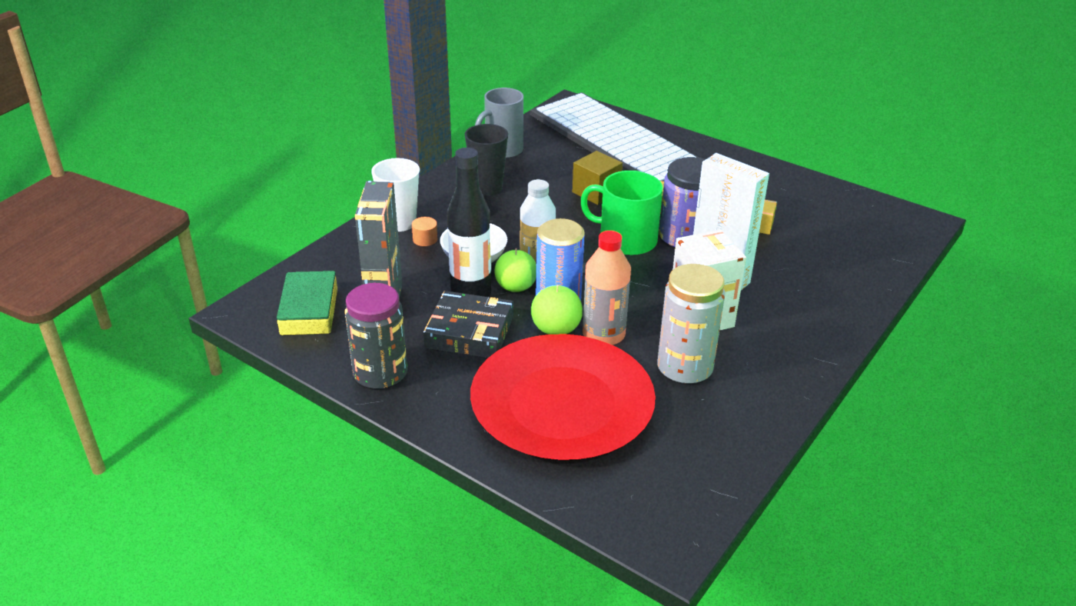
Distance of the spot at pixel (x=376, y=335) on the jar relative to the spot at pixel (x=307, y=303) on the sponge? I get 0.2 metres.
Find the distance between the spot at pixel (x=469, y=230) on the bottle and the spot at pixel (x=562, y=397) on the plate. About 0.27 metres.
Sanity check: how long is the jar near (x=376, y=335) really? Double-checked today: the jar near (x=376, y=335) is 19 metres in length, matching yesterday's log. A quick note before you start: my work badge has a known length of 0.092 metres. It looks closer to 0.14 metres, so I'd double-check that 19 metres.
